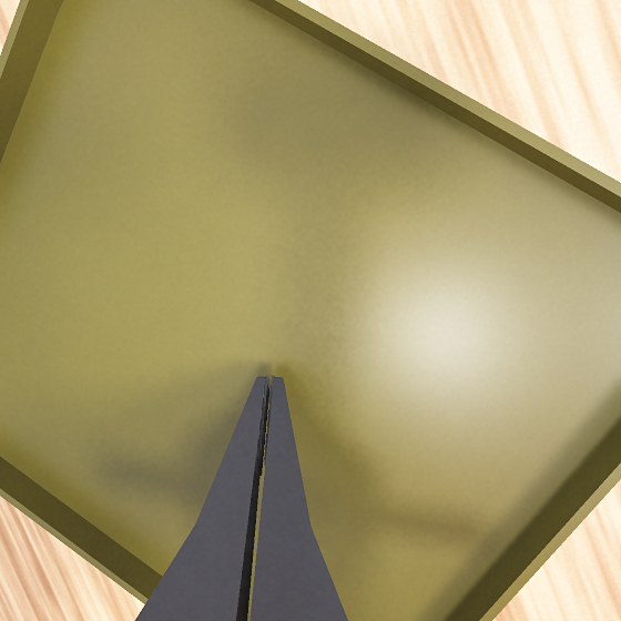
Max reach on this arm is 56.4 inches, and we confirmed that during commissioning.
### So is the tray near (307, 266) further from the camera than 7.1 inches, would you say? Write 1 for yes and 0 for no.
0

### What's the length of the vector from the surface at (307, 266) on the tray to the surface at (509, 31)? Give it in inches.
3.6

